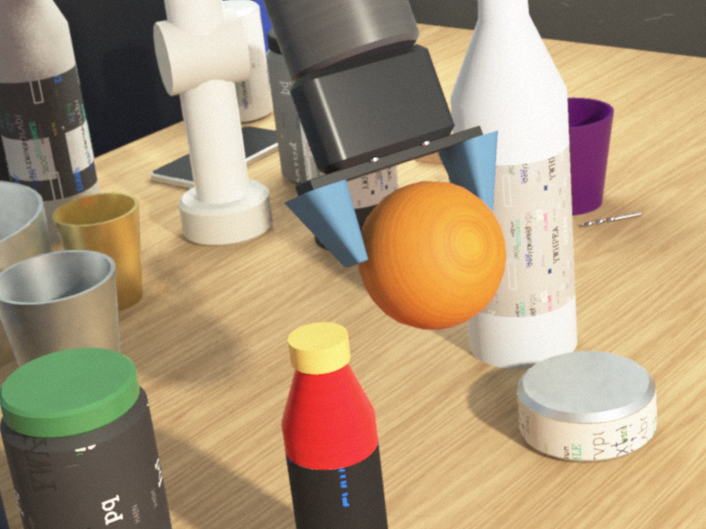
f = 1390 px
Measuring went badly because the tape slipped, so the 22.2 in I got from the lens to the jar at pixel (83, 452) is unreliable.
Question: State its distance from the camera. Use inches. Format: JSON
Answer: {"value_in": 27.3}

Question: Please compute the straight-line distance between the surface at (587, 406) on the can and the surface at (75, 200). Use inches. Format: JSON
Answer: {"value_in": 18.8}

